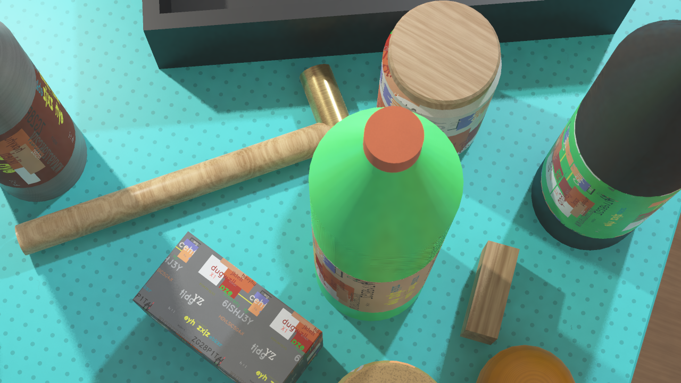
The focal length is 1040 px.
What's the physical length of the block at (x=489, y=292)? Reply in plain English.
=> The overall length of the block at (x=489, y=292) works out to 2.9 inches.
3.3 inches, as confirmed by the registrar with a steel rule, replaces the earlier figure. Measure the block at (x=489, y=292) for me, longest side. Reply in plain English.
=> The longest visible dimension of the block at (x=489, y=292) is 3.3 inches.
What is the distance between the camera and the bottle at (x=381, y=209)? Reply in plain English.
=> The z-distance from the camera to the bottle at (x=381, y=209) is 24.3 inches.
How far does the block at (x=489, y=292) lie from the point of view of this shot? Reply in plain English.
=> The camera sees the block at (x=489, y=292) at a depth of 34.1 inches.
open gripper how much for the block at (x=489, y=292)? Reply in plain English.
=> Edge to edge, the block at (x=489, y=292) spans 1.2 inches.
